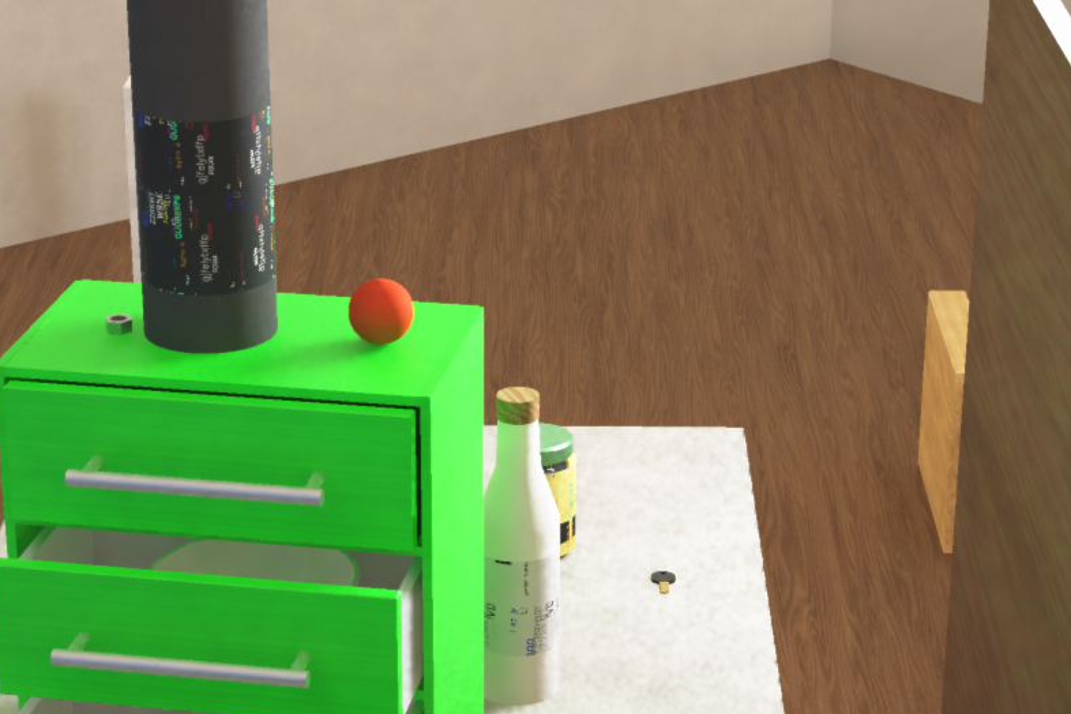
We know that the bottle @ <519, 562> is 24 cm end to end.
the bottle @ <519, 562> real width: 5 cm
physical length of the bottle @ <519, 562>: 24 cm
